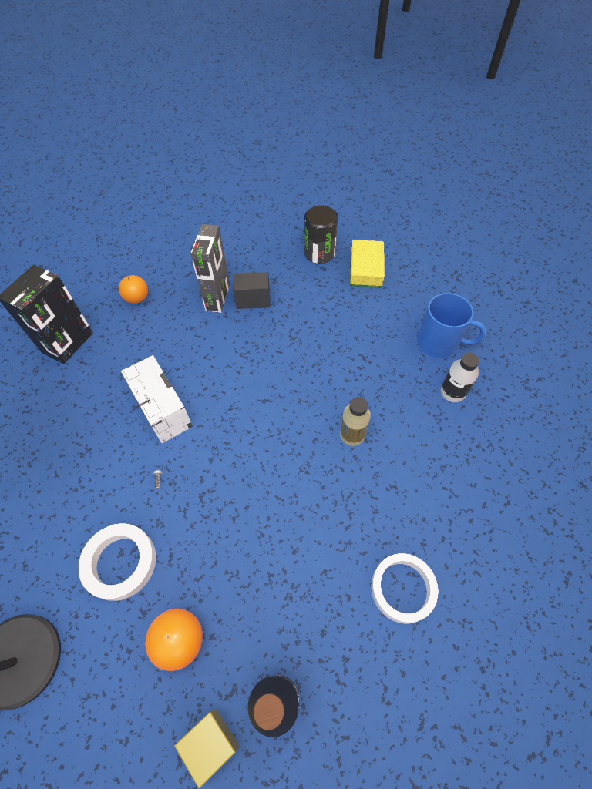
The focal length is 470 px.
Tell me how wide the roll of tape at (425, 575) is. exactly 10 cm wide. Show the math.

True span ≈ 10.0 cm, as given
Answer: 10.0 cm
